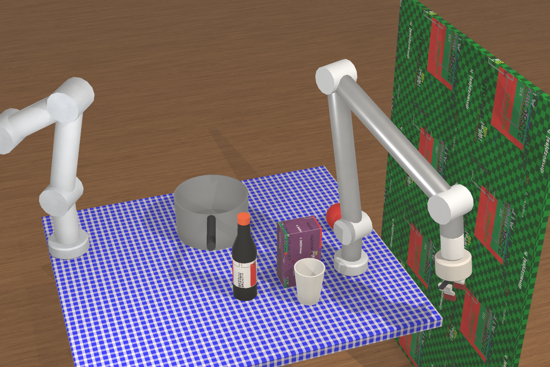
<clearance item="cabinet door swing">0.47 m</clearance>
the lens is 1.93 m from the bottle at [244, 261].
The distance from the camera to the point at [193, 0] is 5.33 m.
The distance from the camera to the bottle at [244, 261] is 1.93 m.
